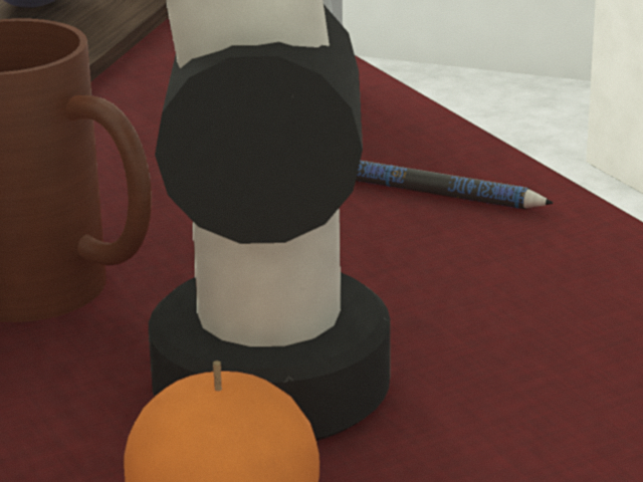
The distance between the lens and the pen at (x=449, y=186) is 0.841 meters.
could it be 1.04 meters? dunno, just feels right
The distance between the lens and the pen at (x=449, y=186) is 0.841 meters.
